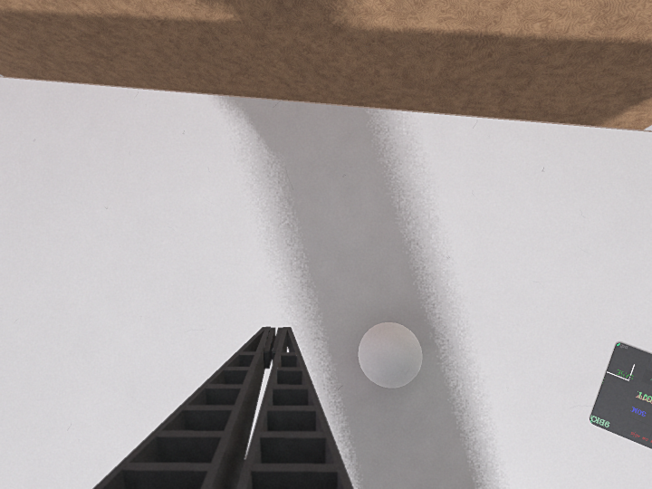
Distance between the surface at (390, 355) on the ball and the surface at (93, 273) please 238 mm
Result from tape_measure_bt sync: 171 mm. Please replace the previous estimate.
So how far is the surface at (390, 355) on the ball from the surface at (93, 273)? 171 mm
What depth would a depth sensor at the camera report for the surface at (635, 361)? 168 mm
